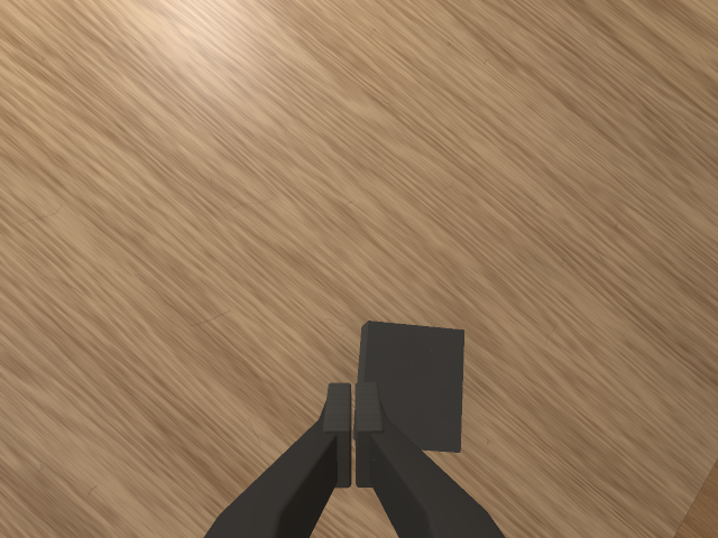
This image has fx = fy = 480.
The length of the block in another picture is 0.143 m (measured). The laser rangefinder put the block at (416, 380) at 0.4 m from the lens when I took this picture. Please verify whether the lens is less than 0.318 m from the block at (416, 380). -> No.
